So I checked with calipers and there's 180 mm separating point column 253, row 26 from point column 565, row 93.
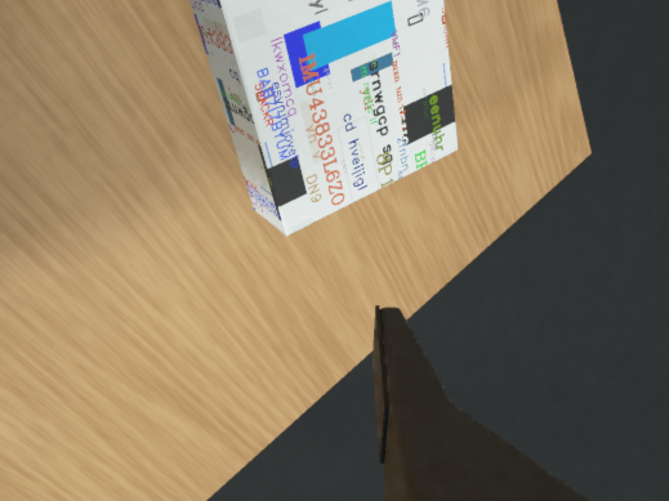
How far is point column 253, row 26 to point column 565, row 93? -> 180 mm
